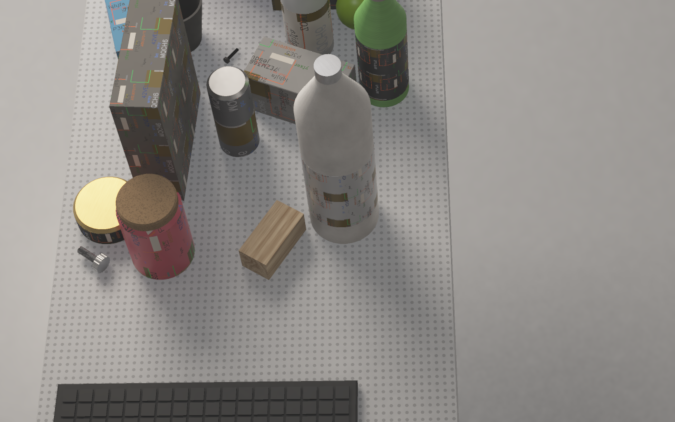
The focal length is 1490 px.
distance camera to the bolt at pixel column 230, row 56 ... 6.7 feet.
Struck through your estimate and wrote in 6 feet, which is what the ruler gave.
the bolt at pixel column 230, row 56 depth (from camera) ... 6 feet.
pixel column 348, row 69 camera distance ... 5.7 feet.
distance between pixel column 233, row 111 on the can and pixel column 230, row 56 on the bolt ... 0.6 feet.
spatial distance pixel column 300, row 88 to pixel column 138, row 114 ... 0.7 feet.
